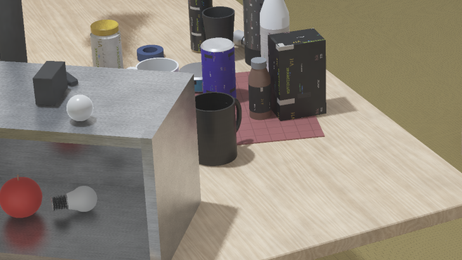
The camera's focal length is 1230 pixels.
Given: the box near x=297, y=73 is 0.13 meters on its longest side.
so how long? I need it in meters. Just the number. 0.13
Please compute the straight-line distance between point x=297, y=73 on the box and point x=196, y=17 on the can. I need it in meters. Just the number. 0.31
